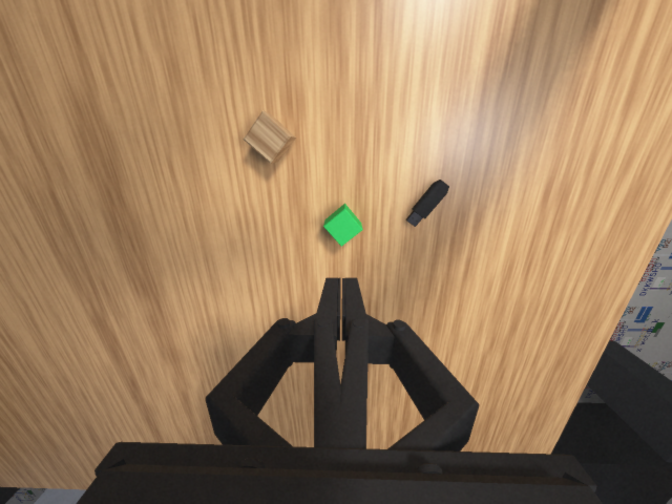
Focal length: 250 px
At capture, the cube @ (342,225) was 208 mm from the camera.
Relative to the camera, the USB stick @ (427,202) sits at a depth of 214 mm.
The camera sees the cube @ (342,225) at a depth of 208 mm.
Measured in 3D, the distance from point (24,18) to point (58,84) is 42 mm.
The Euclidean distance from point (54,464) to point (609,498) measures 1692 mm.
